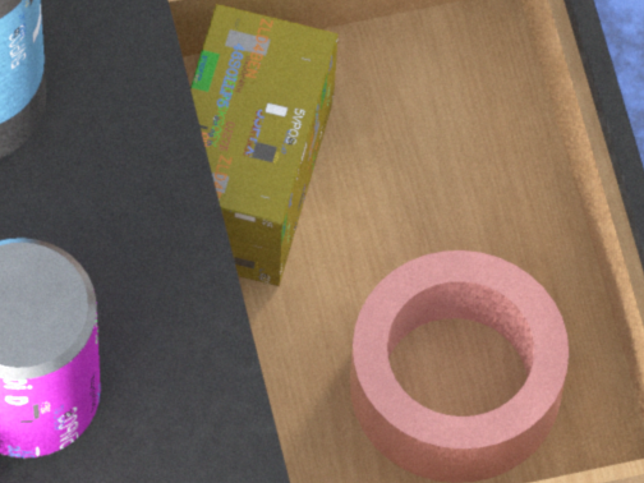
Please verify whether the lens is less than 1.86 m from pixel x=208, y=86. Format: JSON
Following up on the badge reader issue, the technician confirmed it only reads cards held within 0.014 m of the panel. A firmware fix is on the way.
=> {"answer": false}
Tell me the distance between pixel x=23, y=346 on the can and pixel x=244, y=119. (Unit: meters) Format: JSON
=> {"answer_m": 0.24}
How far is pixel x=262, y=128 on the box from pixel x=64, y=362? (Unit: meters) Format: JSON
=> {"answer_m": 0.24}
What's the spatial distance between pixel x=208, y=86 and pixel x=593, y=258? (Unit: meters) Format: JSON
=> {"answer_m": 0.23}
